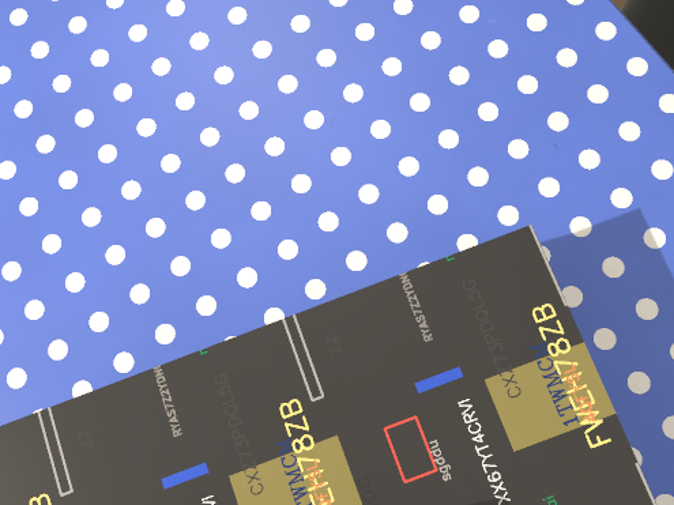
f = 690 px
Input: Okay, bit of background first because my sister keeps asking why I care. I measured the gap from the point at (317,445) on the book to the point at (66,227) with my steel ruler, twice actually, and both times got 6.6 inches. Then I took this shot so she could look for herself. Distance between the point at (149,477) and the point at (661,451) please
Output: Approx. 8.5 inches.
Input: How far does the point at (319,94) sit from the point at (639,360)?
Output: Approx. 7.6 inches.
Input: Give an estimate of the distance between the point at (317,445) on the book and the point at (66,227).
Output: 6.6 inches.
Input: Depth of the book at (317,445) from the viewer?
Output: Approx. 10.7 inches.
